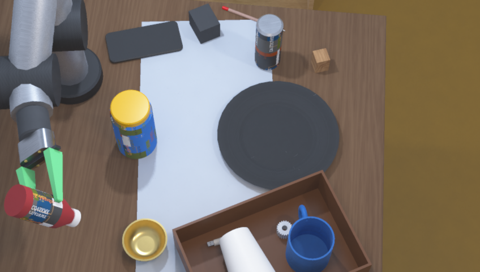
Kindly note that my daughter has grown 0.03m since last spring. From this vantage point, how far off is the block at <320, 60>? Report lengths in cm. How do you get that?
Actual size ≈ 3.7 cm
Endpoints: (311, 62), (329, 58)
Size in pixels = √((329 - 311)² + (62 - 58)²) = 18 px
Focal length ≈ 870 px
Depth = focal length × actual size / size in pixels = 870 × 3.7 / 18 = 178.8 cm
